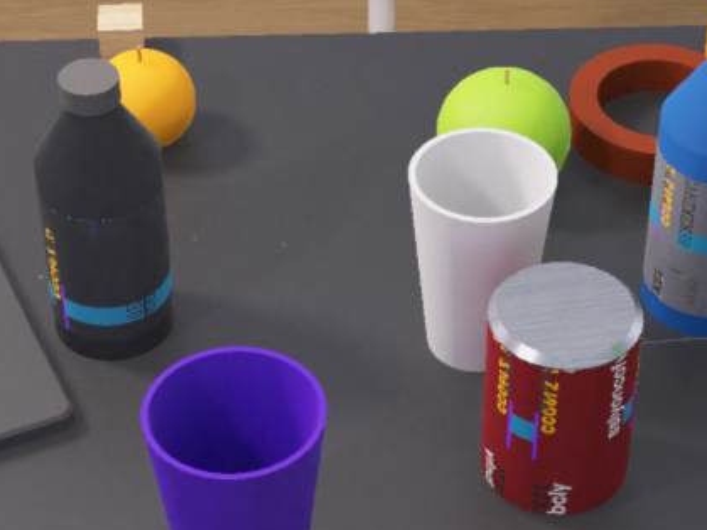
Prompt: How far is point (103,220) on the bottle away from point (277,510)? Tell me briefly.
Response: It comes to 7.9 in.

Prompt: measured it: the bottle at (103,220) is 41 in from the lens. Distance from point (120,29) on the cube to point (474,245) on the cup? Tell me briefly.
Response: Straight line: 13.3 in.

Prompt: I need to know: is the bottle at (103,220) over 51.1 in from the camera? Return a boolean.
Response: False

